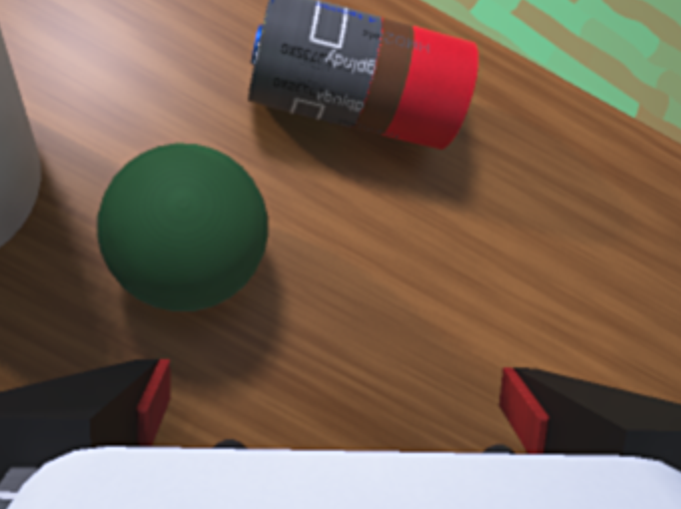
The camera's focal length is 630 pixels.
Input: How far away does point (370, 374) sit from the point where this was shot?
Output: Depth: 0.185 m.
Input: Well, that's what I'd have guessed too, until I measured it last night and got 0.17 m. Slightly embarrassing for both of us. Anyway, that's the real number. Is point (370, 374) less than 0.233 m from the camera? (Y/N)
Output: Y
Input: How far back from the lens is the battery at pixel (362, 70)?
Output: Depth: 0.157 m.
